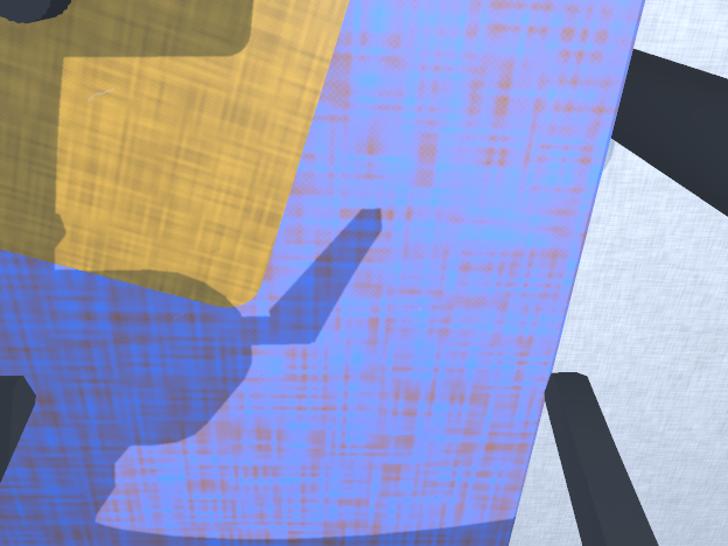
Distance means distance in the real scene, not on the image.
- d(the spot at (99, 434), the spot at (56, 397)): 2.3 centimetres
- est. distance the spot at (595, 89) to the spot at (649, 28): 71.5 centimetres
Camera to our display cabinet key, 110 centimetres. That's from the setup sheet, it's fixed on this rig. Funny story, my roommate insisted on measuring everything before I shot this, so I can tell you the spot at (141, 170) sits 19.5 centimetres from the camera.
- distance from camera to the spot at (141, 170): 19.5 centimetres
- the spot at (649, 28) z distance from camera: 80.7 centimetres
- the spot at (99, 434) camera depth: 24.9 centimetres
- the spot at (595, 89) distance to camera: 19 centimetres
